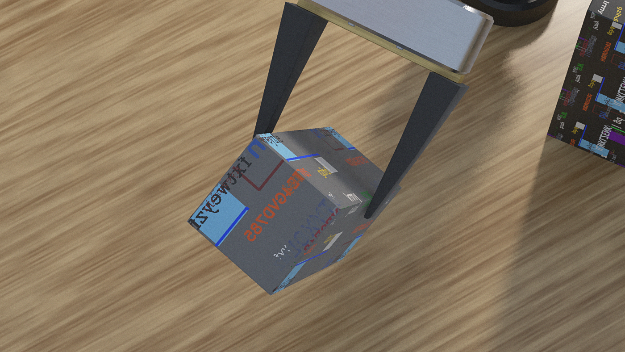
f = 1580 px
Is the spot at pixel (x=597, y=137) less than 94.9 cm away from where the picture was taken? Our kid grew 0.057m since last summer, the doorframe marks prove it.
No.
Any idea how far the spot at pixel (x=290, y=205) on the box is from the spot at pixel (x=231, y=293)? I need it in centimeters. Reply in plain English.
Straight-line distance, the spot at pixel (x=290, y=205) on the box to the spot at pixel (x=231, y=293): 32.9 cm.
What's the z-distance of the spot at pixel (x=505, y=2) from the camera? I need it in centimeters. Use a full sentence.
The spot at pixel (x=505, y=2) has a depth from the camera of 129.6 cm.
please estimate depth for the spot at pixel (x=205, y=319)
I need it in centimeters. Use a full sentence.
The spot at pixel (x=205, y=319) has a depth from the camera of 122.8 cm.
